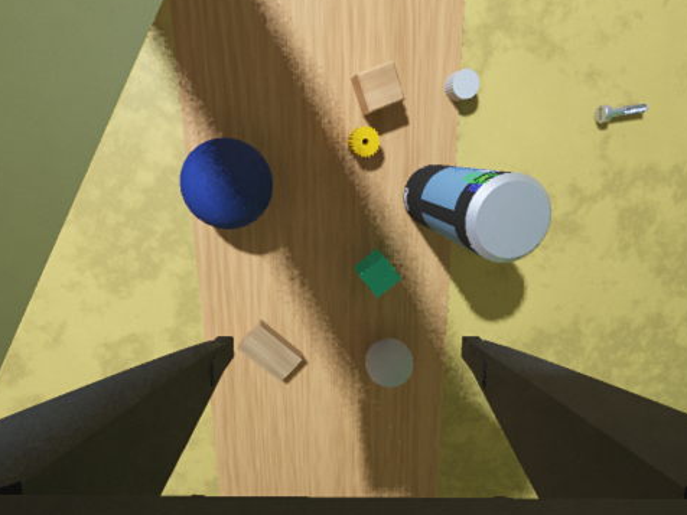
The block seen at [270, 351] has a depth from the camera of 37 cm.
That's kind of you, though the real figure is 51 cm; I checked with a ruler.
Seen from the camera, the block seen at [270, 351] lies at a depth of 51 cm.
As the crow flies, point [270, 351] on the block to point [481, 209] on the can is 31 cm.
